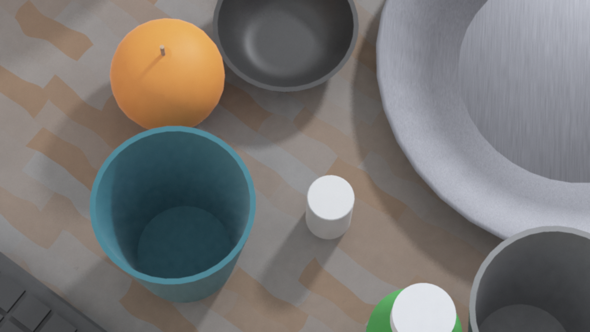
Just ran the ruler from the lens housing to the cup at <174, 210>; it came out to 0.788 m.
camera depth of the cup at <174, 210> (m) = 0.788
